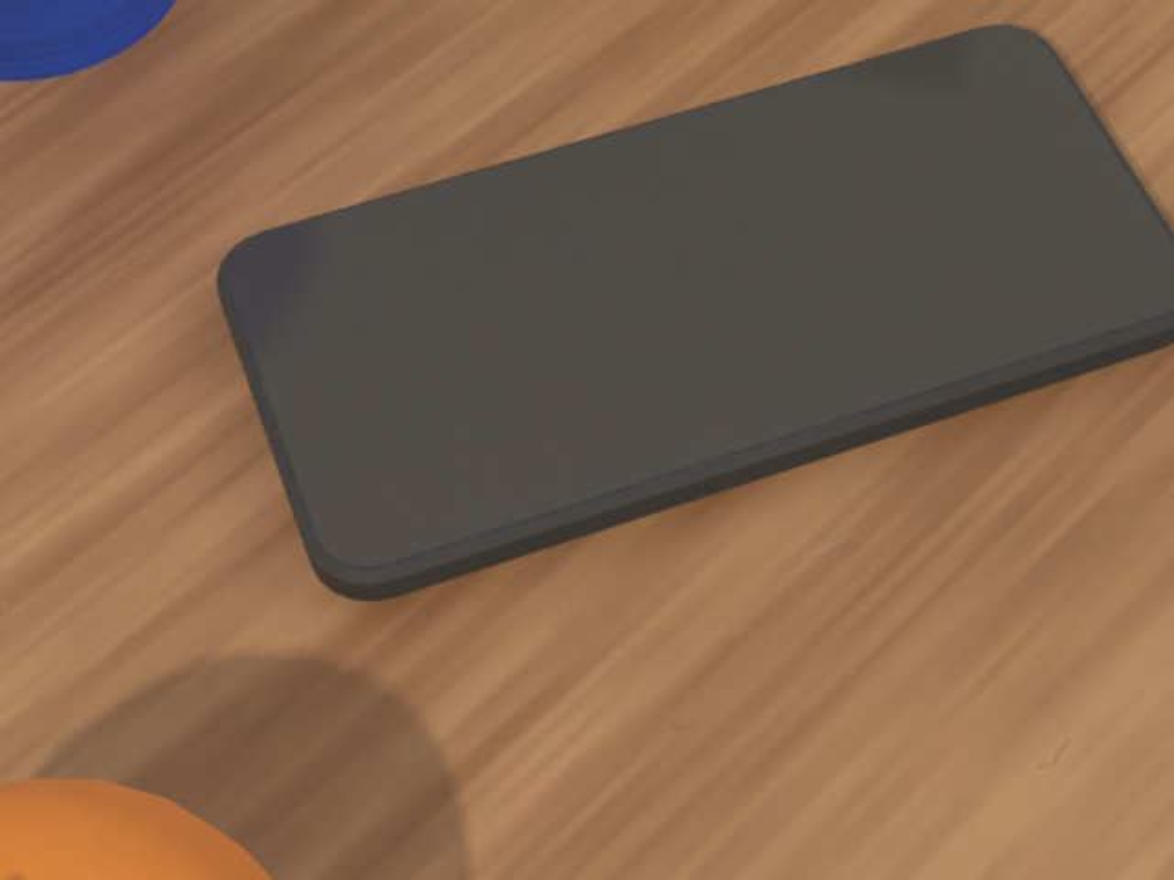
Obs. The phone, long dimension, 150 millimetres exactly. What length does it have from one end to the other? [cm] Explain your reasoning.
True size ≈ 15.0 cm, as given
There's nothing to calculate: the length is 15.0 cm.
